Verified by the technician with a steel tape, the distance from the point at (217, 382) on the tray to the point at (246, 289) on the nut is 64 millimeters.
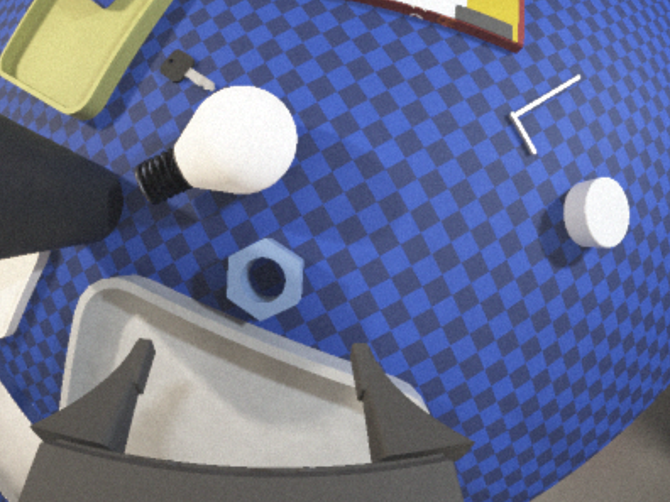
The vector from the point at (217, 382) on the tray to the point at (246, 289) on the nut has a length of 64 millimeters.
